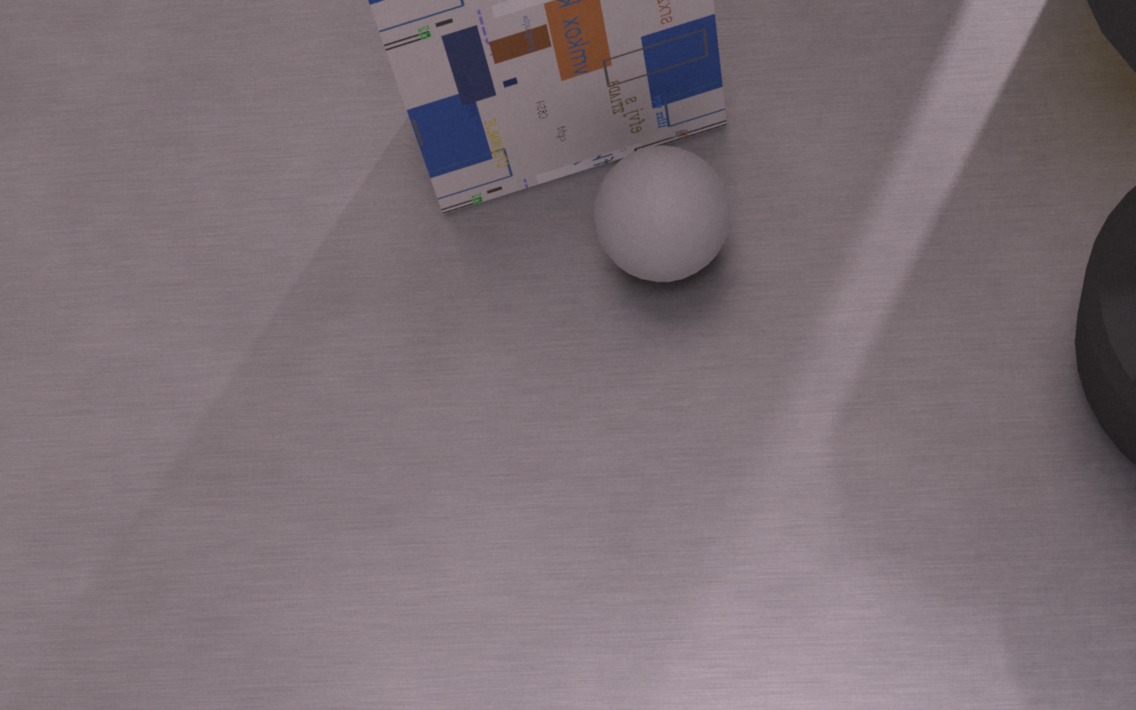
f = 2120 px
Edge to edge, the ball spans 0.039m.
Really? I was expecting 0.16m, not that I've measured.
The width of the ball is 0.039m.
